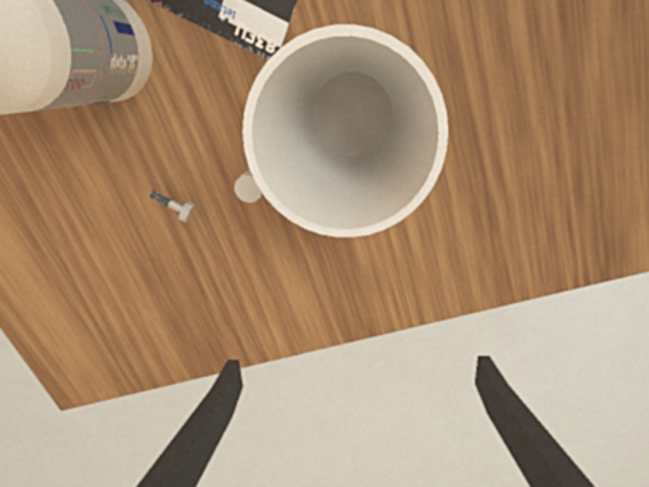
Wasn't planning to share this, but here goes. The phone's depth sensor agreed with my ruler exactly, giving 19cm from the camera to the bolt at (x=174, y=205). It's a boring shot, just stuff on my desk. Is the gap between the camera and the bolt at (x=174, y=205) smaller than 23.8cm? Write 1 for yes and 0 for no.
1
